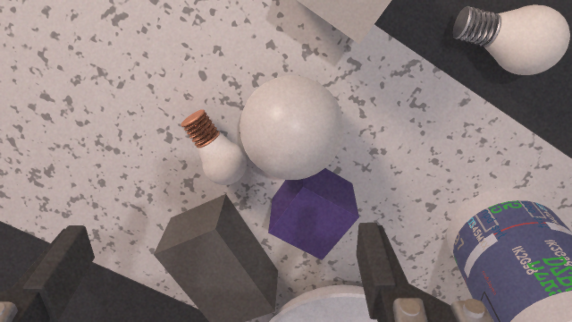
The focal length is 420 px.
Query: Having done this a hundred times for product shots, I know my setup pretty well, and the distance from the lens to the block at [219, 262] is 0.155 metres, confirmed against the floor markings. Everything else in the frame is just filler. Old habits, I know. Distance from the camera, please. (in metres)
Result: 0.155 metres
